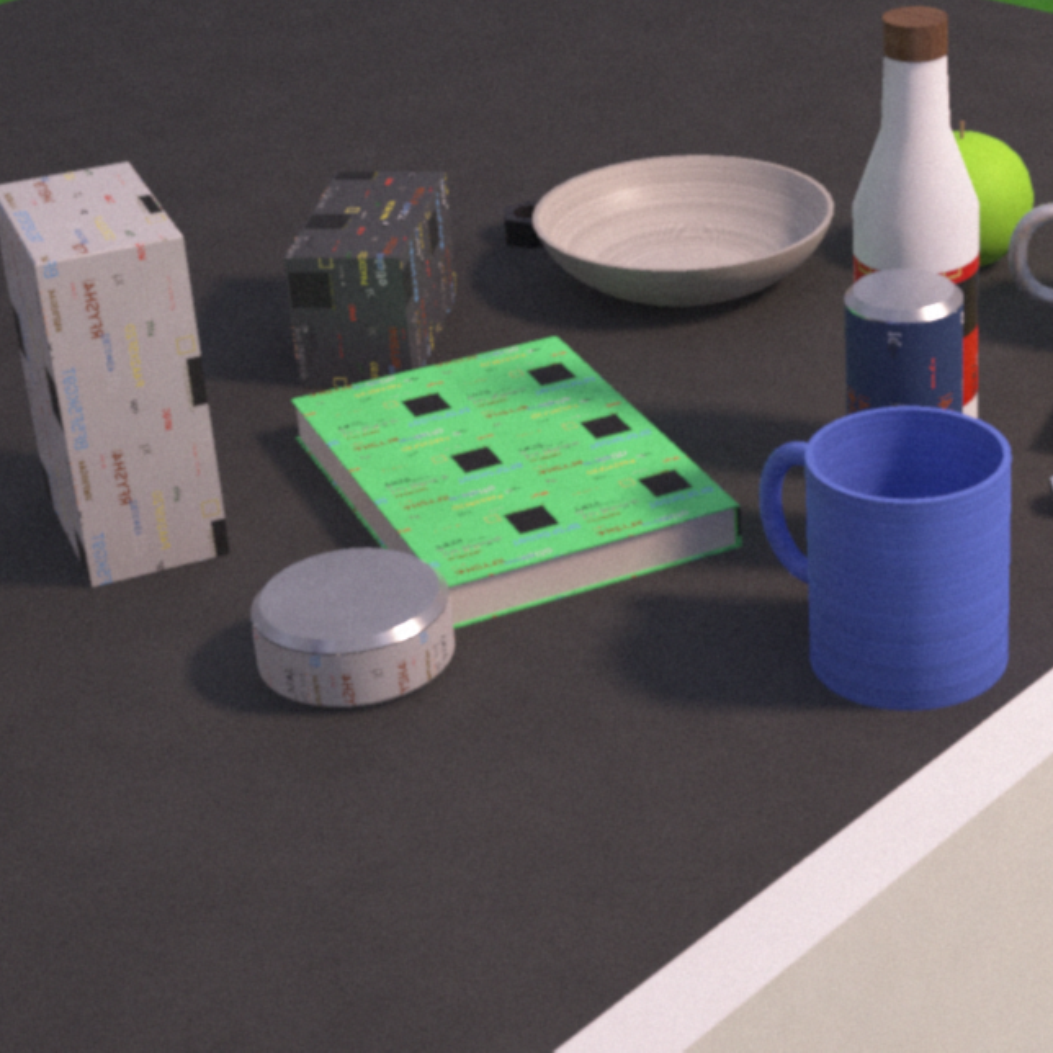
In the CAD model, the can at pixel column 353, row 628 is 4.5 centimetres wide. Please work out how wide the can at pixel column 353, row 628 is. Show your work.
Real size ≈ 4.5 cm (your figure)
Answer: 4.5 cm
